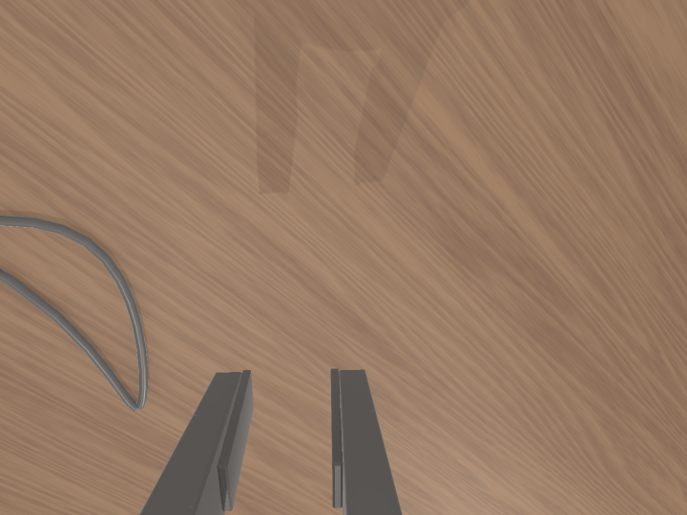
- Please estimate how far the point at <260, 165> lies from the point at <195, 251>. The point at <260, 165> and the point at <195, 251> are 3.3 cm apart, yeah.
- Using the given value, 3.3 cm.
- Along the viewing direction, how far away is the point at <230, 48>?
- The depth is 12.4 cm.
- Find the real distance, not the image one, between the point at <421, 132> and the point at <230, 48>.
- Straight line: 5.6 cm.
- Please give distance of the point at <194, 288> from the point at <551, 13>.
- 12.9 cm
